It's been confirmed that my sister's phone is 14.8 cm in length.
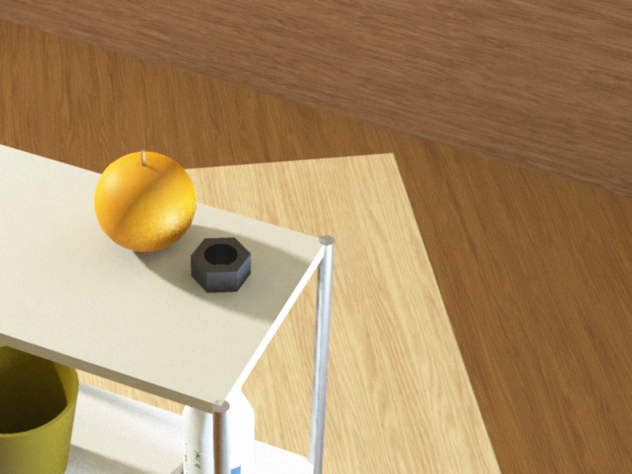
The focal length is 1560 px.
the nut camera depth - 97 cm
